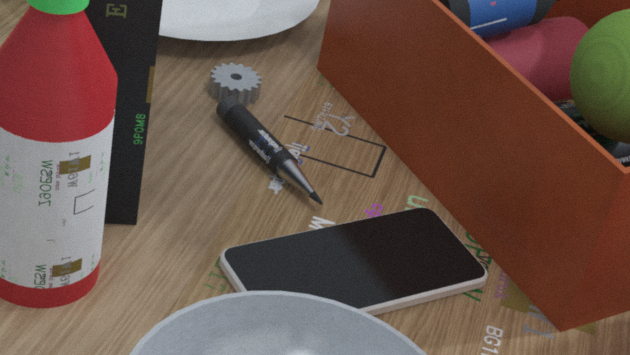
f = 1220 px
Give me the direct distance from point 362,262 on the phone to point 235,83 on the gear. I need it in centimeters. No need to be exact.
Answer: 19
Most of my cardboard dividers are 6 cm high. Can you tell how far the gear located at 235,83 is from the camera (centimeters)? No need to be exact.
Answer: 86
